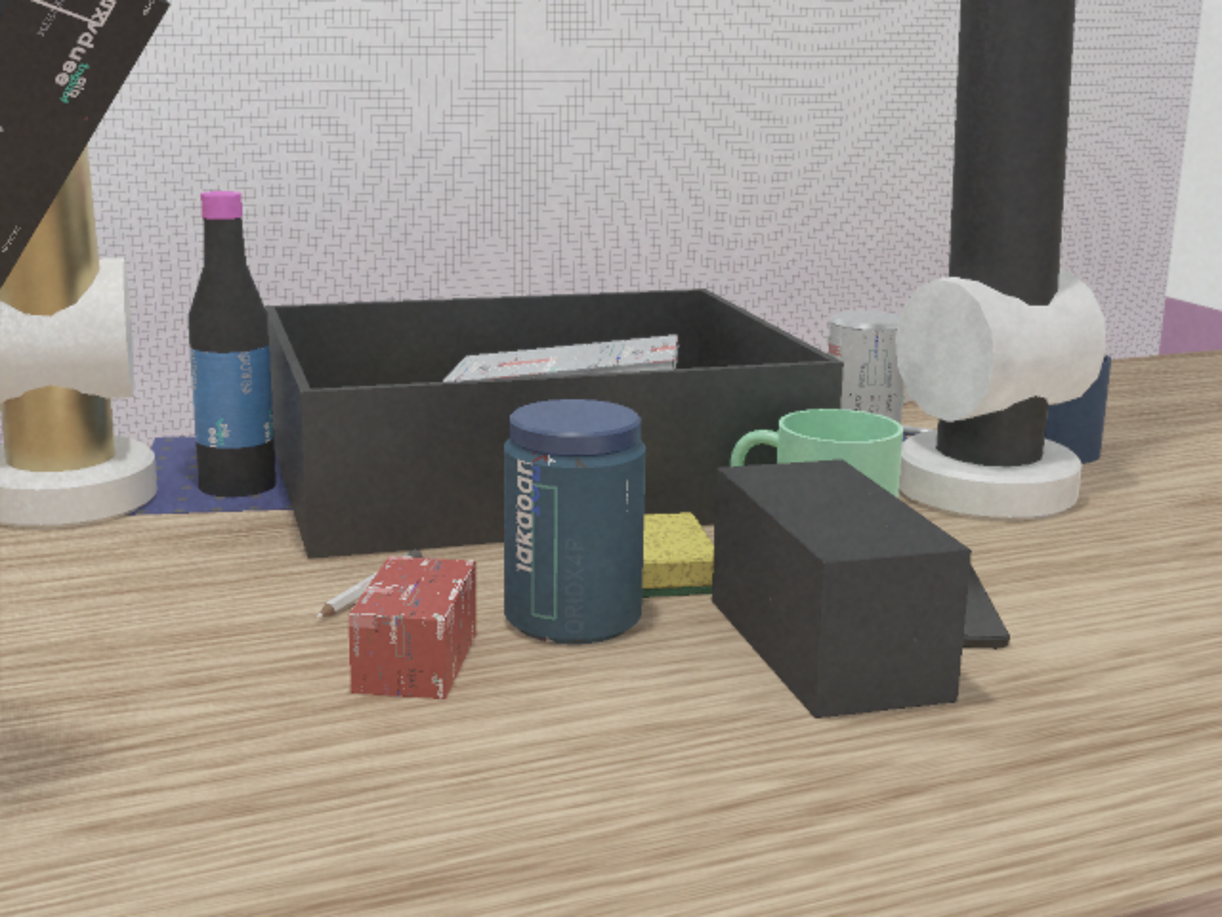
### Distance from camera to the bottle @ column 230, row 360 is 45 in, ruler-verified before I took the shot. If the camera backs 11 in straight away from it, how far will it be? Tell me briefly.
That would be 56 in.

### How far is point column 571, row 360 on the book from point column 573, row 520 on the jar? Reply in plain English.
Straight-line distance, point column 571, row 360 on the book to point column 573, row 520 on the jar: 12.8 in.

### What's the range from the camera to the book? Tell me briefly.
Measured from the camera, the book is 47.2 in away.

